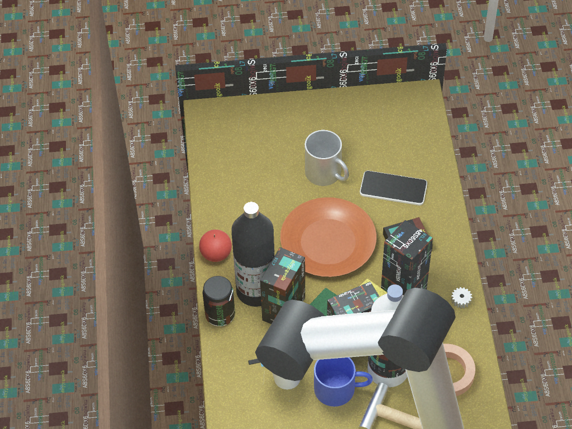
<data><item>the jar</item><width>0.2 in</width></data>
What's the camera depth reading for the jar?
approx. 9.9 feet

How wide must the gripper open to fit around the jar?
I think there's been a mix-up: it looks like 0.2 feet, not 0.2 in.

